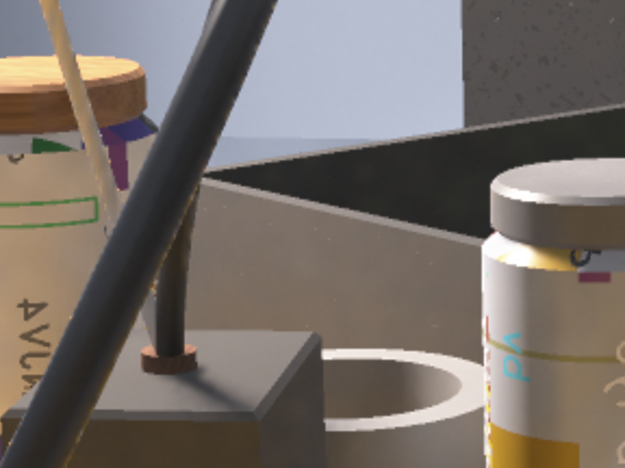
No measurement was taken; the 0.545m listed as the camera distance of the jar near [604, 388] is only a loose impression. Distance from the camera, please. 0.712m
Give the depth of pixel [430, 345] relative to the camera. 0.931m
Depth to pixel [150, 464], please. 0.655m
